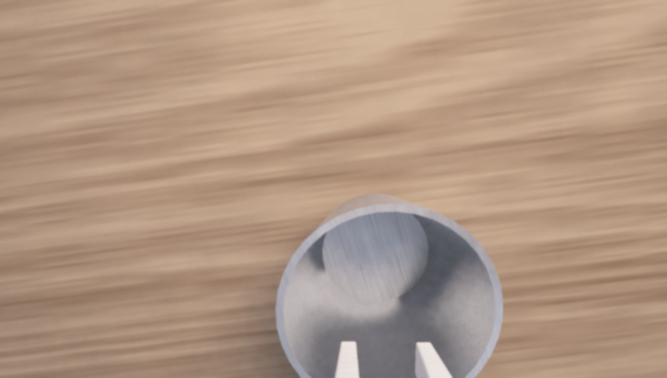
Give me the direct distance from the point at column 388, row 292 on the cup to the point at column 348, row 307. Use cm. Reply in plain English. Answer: About 2.5 cm, straight-line.
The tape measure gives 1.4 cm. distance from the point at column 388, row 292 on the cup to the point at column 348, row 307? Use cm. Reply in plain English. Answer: It comes to 1.4 cm.
